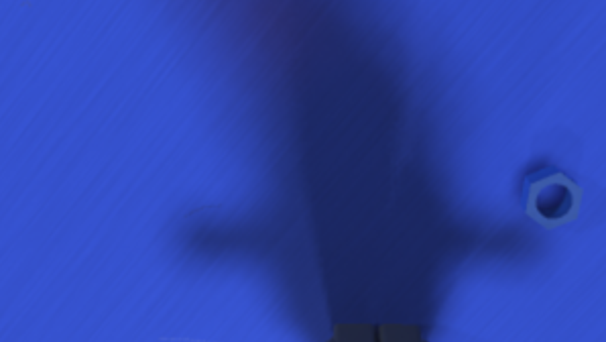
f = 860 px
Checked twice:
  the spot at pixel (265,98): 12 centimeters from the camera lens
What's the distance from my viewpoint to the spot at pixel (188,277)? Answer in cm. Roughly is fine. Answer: 13 centimeters from the camera.
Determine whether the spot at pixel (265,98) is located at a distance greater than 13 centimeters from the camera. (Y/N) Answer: N
